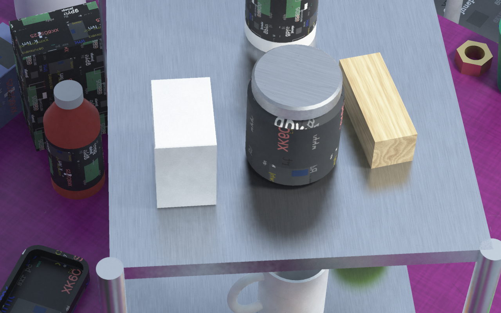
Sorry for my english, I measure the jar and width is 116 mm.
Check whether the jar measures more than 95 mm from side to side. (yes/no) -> Yes
